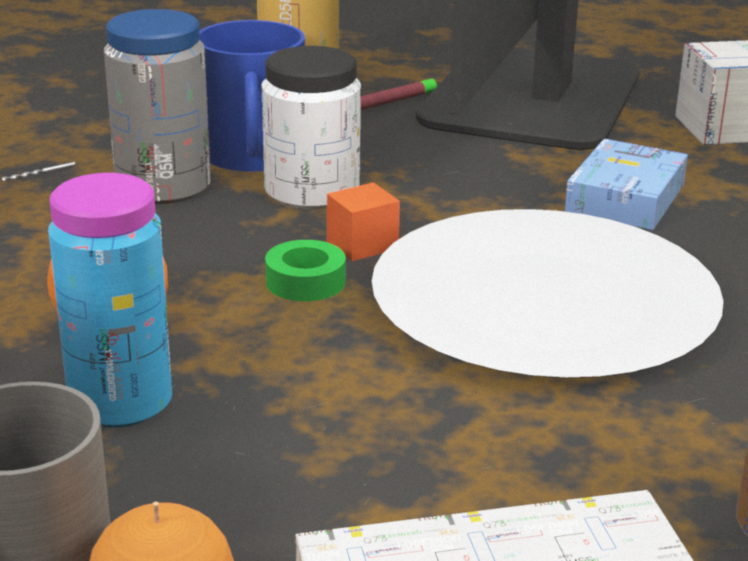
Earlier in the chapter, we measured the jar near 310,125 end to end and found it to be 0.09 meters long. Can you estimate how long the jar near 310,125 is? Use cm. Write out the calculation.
True size: about 9.0 cm (as stated)
No estimate is needed, so the answer is 9.0 cm.
